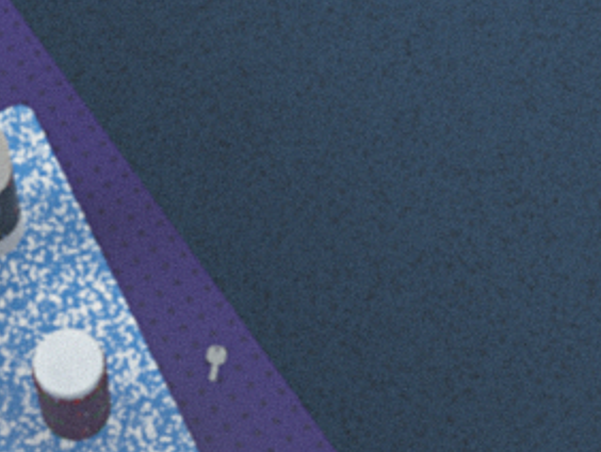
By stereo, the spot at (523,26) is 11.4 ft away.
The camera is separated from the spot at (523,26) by 11.4 ft.
